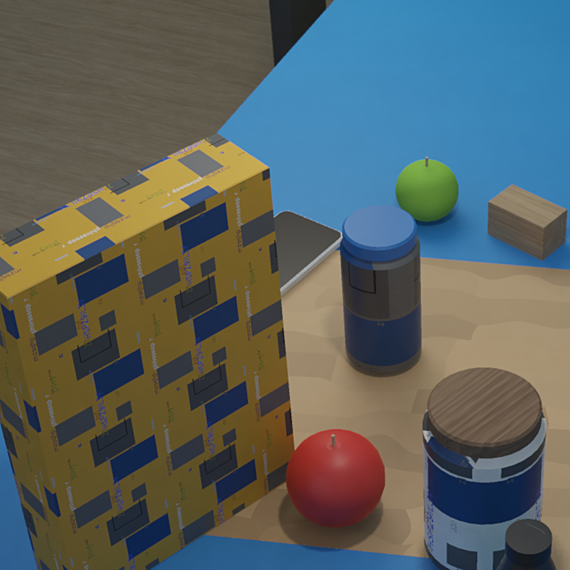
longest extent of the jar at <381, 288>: 14 cm.
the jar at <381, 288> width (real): 6 cm.
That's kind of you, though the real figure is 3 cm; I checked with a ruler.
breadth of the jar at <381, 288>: 3 cm.
